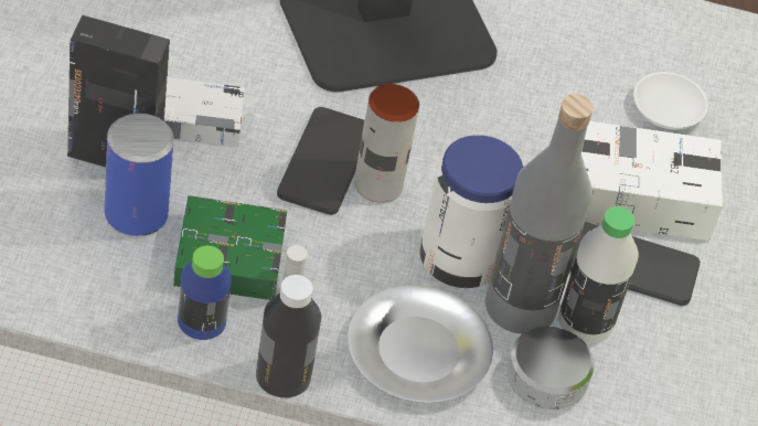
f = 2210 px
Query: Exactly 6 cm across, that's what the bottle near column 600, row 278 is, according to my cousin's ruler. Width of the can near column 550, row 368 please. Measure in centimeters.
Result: about 9 cm
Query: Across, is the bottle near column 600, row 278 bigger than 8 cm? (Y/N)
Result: N
